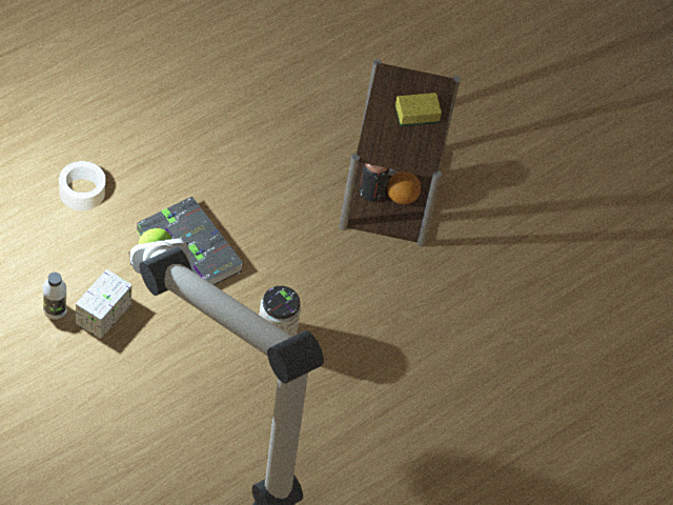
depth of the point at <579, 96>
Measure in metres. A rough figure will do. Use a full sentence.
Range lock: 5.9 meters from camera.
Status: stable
The point at <579, 96> sits 5.9 meters from the camera.

